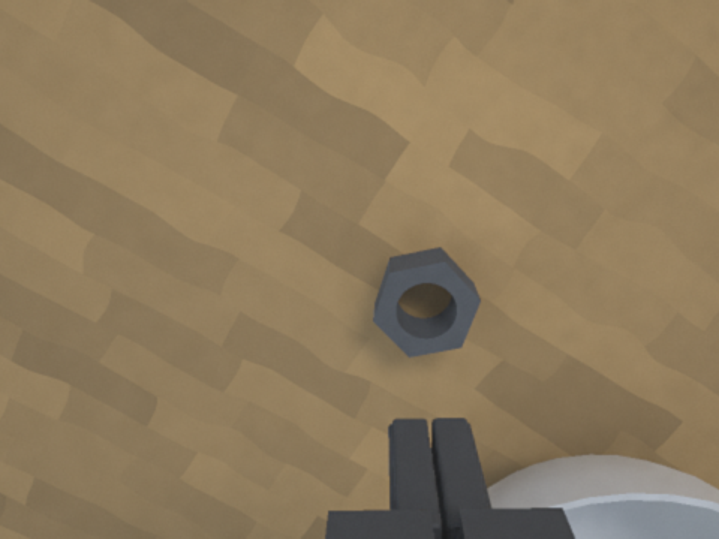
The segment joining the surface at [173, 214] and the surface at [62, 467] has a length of 0.15 metres.
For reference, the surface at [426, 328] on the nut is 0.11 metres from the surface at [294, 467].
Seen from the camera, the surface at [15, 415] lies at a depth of 0.28 metres.
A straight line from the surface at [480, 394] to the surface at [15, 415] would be 0.24 metres long.
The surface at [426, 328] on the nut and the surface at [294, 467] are 0.11 metres apart.
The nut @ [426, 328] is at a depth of 0.23 metres.
